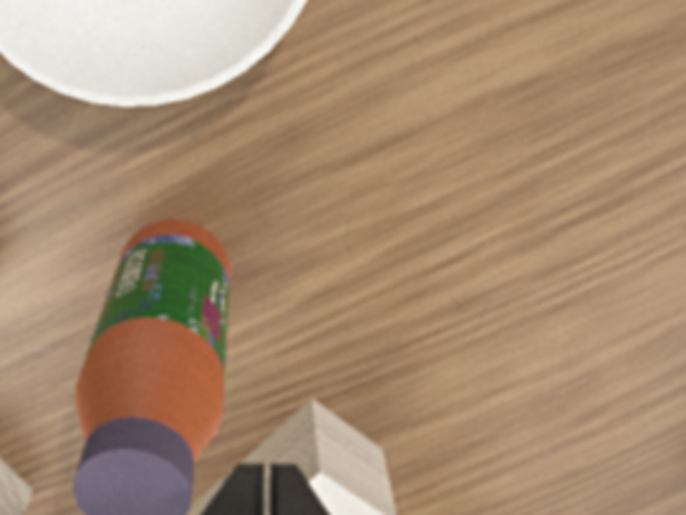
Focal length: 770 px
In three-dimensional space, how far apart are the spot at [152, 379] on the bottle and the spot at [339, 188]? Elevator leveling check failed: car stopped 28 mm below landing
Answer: Close to 118 mm.
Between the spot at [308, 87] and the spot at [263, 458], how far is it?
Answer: Roughly 158 mm in a straight line.
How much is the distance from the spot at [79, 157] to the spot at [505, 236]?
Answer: roughly 167 mm
